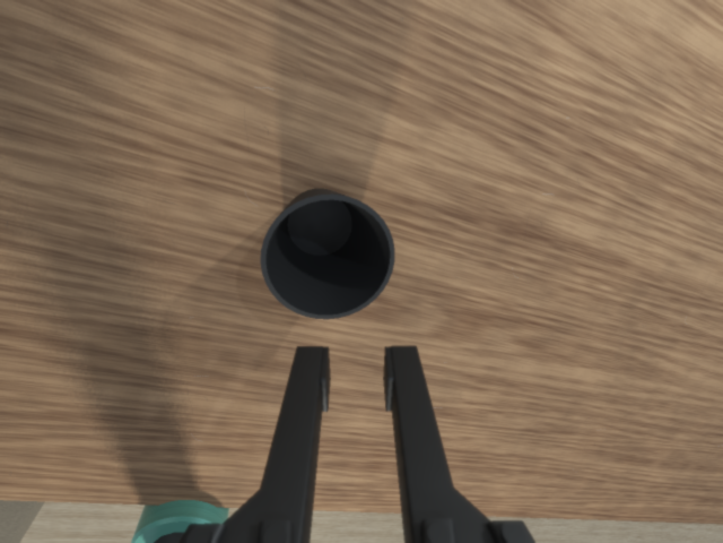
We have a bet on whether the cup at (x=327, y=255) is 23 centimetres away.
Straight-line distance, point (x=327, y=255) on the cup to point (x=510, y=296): 18 centimetres.
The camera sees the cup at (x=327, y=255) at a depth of 28 centimetres.
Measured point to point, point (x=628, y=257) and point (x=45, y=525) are 235 centimetres apart.
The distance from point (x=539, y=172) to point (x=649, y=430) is 41 centimetres.
